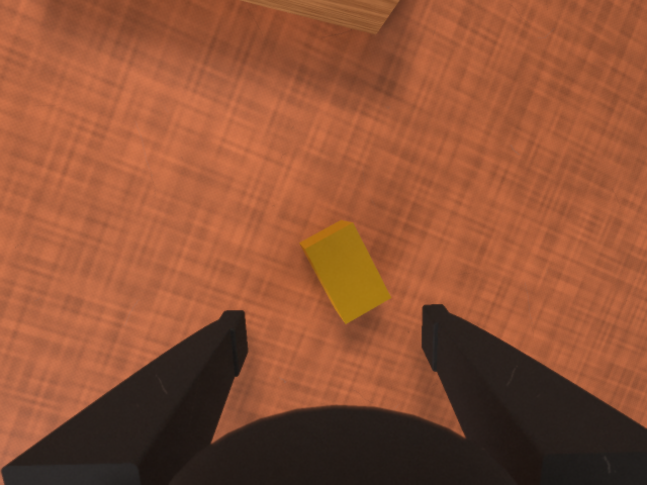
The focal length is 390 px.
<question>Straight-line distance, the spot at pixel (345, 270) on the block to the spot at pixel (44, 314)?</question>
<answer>120 millimetres</answer>
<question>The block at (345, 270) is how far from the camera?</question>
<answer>149 millimetres</answer>
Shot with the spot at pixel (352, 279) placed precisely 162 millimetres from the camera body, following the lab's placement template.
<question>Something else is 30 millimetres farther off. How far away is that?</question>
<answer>192 millimetres</answer>
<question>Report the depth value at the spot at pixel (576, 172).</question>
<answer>201 millimetres</answer>
